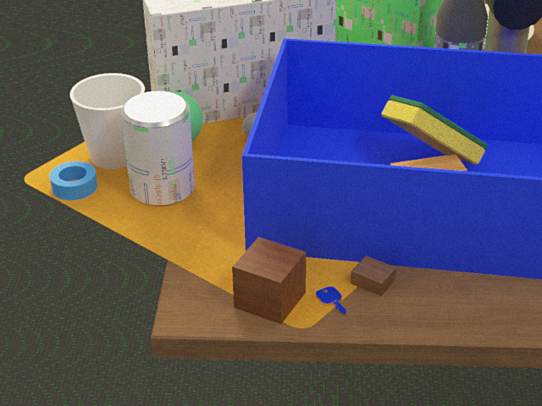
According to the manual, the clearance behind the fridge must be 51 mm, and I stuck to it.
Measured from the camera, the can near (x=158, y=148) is 1097 mm away.
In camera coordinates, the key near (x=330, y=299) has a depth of 1009 mm.
